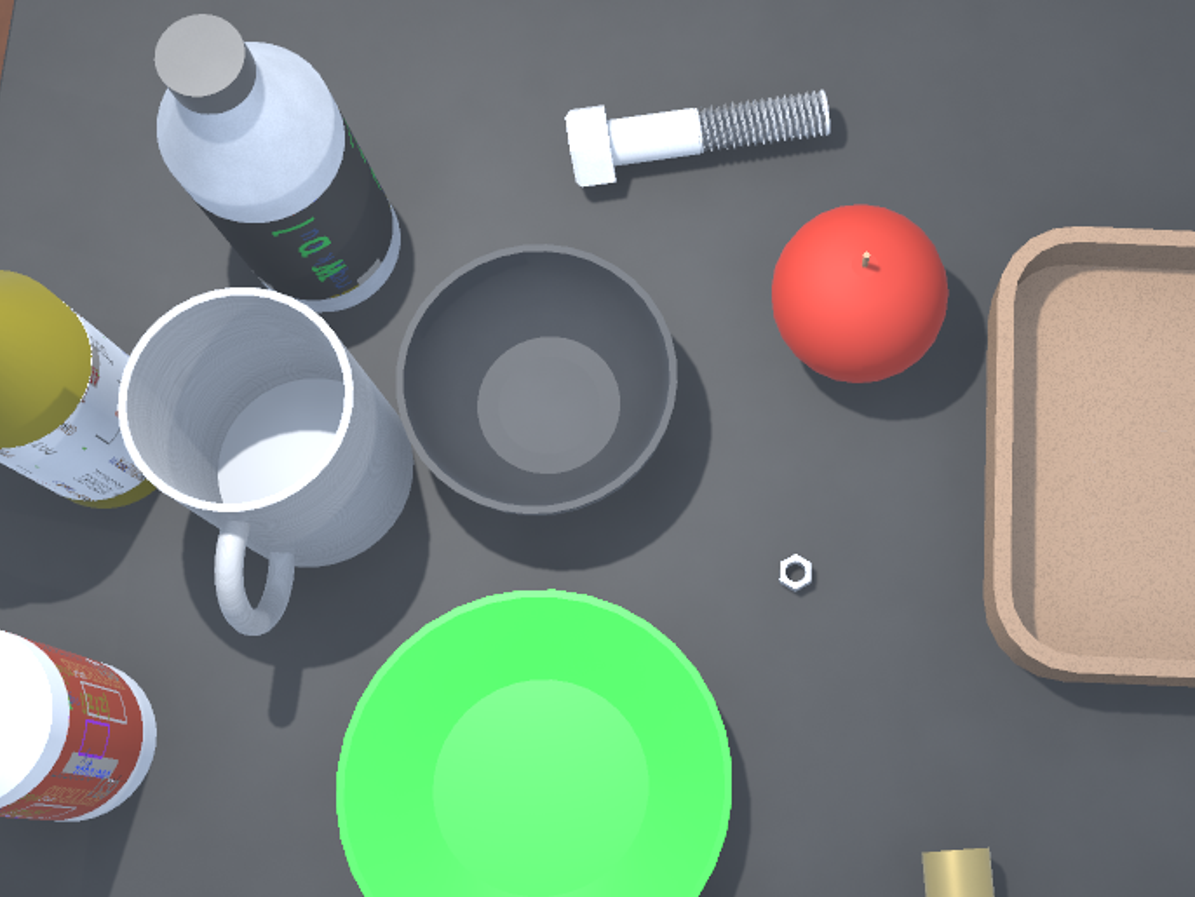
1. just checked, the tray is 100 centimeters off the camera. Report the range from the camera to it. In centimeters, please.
100
